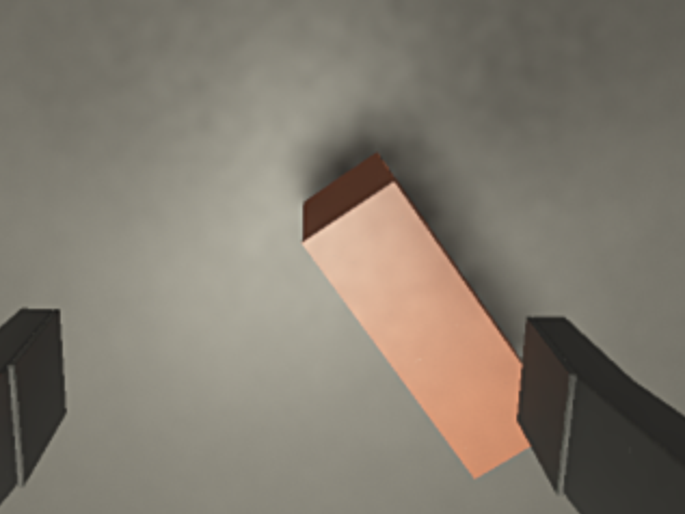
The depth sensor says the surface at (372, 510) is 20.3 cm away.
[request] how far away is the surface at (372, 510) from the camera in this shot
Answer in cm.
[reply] It's 20.3 centimetres away.
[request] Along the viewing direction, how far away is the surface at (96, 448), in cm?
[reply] That's 19.2 centimetres.
